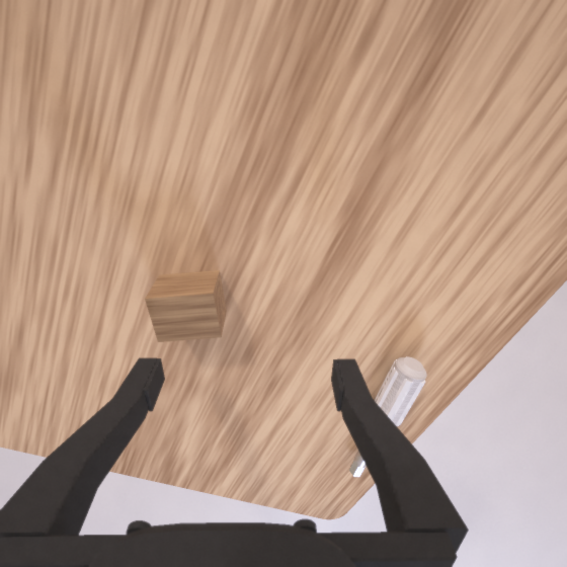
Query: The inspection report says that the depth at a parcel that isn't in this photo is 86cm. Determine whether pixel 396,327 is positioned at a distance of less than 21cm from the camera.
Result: yes
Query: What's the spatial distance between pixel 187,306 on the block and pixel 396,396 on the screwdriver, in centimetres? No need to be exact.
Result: 12
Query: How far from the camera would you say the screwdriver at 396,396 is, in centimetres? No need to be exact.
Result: 18
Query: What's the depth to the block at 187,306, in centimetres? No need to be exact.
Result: 14
